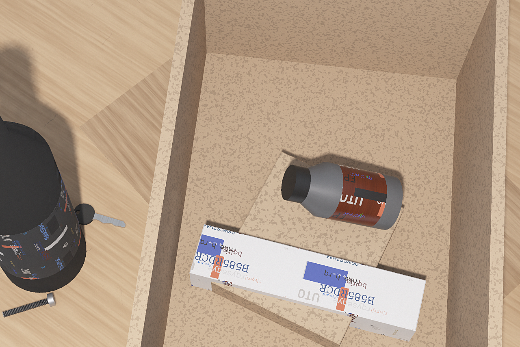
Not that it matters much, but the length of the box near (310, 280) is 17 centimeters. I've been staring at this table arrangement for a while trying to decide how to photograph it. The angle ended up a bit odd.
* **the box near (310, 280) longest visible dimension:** 17 centimeters.
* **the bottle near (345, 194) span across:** 4 centimeters.
